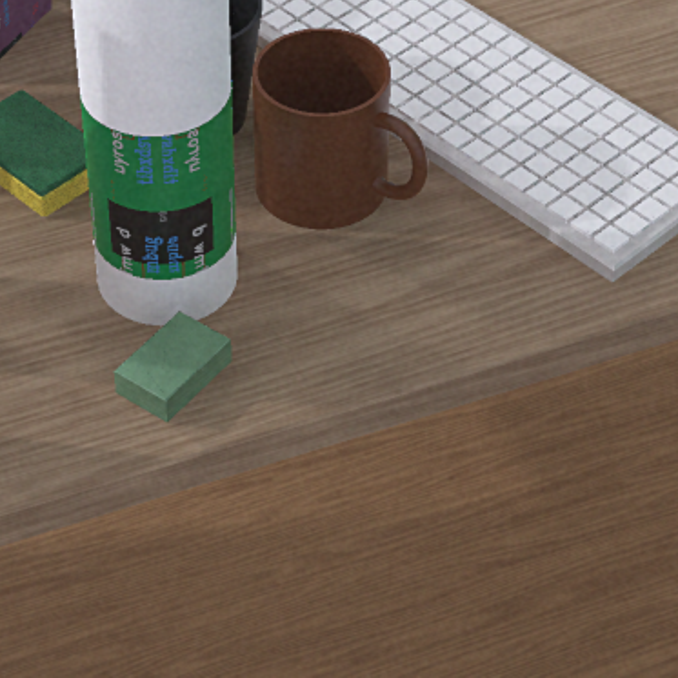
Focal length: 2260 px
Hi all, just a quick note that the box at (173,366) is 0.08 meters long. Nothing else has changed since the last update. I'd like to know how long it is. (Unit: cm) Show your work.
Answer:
Physical size ~ 8.0 cm (given)
So the length is 8.0 cm.
